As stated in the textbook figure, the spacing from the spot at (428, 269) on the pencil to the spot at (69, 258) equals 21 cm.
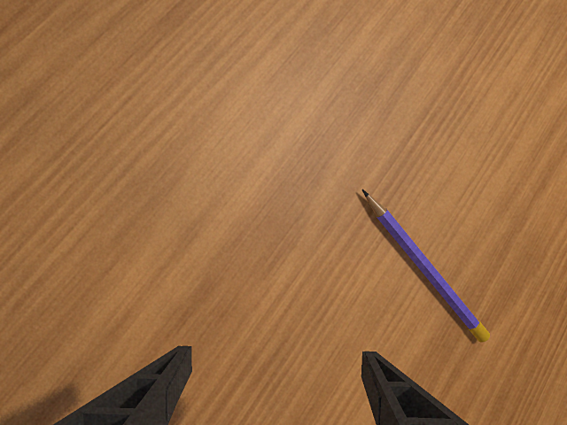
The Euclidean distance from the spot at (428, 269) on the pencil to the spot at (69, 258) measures 21 cm.
